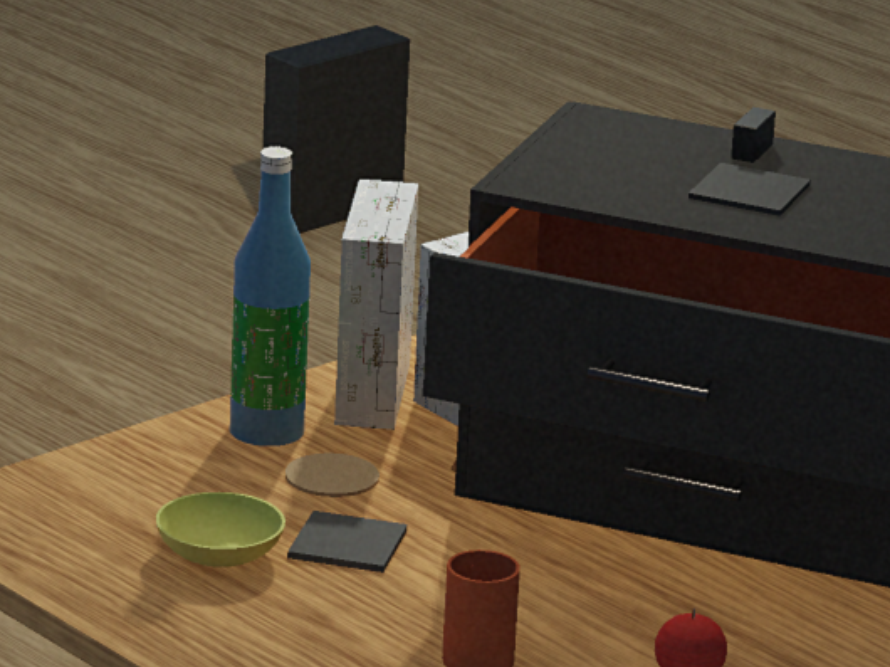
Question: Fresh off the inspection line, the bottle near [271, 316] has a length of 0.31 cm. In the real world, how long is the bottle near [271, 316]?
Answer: That 0.31 cm doesn't fit this picture. I'd estimate 0.31 metres.

